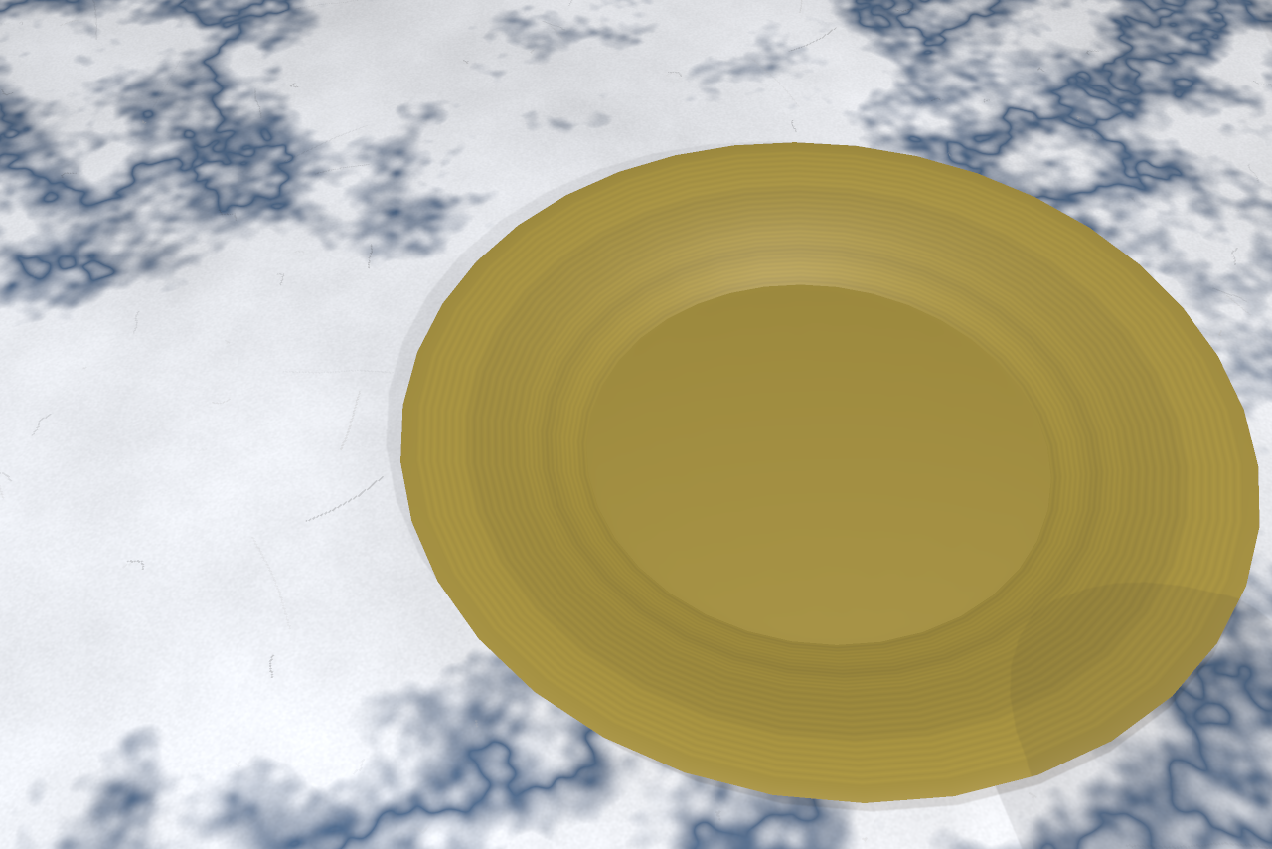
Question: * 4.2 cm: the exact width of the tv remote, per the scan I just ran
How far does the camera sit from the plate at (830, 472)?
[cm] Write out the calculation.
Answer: Actual span ≈ 17.3 cm
Edge pixels: (413, 366), (1247, 578)
Span in the image = √((1247 - 413)² + (578 - 366)²) = 861 px
Focal length ≈ 1370 px
Distance from the camera = focal length × actual span / span in the image = 1370 × 17.3 / 861 = 27.5 cm
